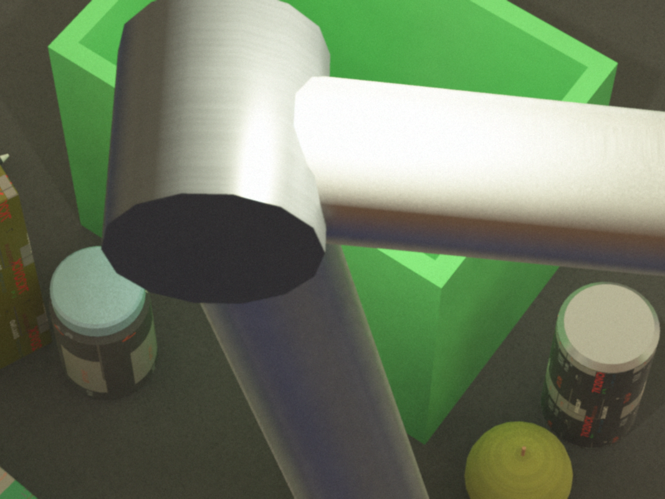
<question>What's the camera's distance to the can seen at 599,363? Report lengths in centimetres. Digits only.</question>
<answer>134.6</answer>
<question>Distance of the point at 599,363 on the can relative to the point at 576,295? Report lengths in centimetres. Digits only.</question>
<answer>5</answer>
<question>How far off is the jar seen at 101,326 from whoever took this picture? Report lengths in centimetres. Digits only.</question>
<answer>137.6</answer>
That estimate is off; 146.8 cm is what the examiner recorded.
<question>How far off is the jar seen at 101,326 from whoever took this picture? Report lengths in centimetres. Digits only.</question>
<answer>146.8</answer>
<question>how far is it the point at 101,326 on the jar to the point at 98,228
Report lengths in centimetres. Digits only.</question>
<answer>17</answer>
